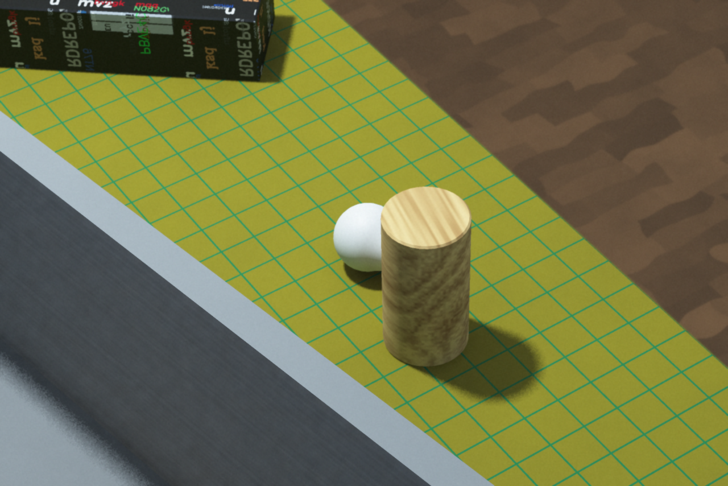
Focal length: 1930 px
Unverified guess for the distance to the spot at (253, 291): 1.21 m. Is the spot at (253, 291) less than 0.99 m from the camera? yes
